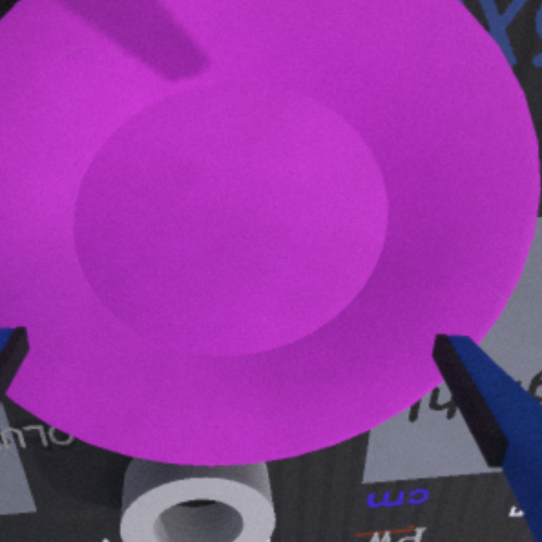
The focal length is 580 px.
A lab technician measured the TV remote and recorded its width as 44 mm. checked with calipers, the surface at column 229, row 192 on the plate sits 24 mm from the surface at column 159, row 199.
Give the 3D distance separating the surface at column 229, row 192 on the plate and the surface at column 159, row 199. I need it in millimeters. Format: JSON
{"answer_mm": 24}
